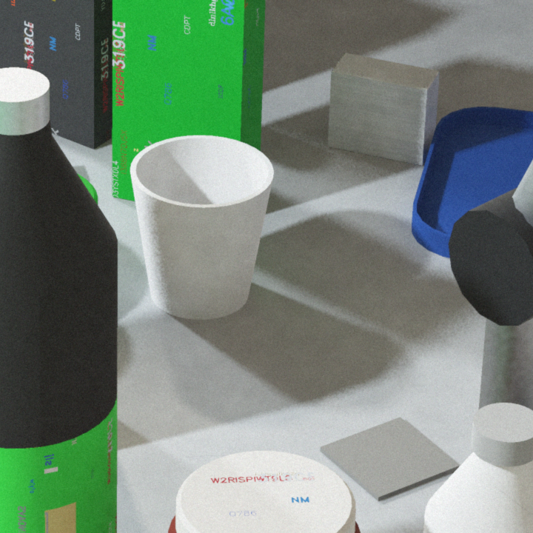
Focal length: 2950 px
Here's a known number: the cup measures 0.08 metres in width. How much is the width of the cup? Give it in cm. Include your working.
Real size ~ 8.0 cm, as given
Answer: 8.0 cm
